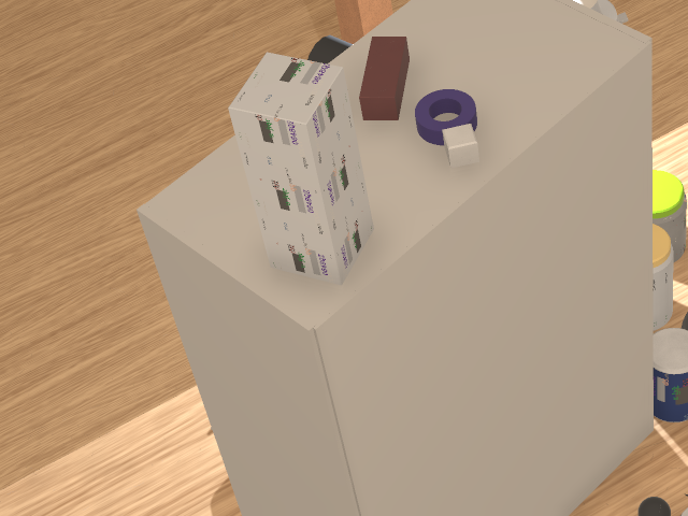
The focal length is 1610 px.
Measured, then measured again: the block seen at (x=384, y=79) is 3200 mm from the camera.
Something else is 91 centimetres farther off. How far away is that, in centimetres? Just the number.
411
